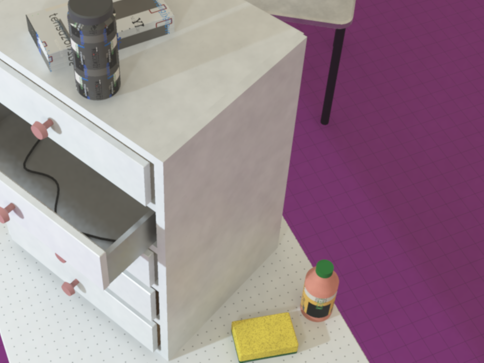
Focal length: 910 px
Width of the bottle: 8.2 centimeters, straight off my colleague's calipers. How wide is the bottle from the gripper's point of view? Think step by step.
Real span = 8.2 cm (given)
There's nothing to calculate: the width is 8.2 cm.
